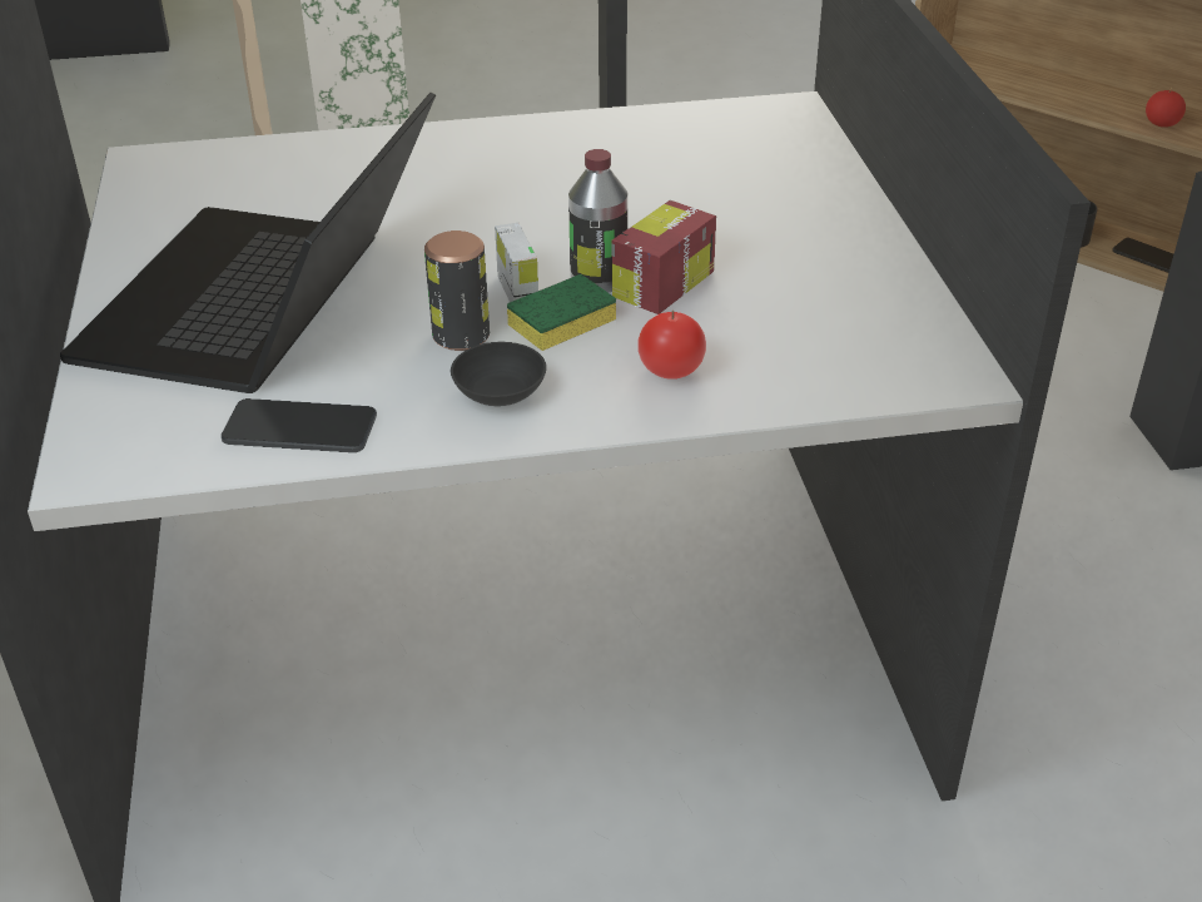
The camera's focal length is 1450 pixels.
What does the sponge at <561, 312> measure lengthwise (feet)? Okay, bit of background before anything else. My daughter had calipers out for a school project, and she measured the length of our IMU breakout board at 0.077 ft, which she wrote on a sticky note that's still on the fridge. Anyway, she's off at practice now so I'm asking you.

0.4 ft

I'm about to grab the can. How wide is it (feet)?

0.2 ft

